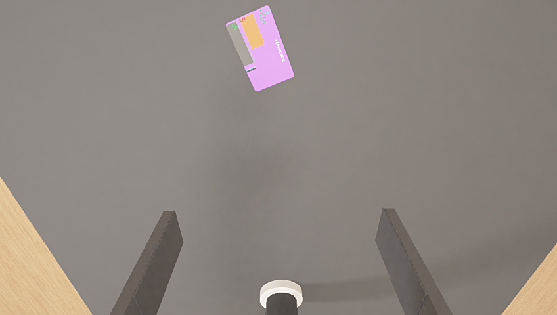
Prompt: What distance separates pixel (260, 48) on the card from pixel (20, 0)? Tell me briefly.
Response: It's about 26.4 cm.

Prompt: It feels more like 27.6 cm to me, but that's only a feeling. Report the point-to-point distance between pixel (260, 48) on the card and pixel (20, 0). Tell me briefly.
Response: It's about 26.4 cm.

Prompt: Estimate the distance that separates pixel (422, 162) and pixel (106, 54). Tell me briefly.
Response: It comes to 45.8 cm.

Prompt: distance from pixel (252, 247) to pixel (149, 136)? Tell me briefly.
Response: 27.2 cm

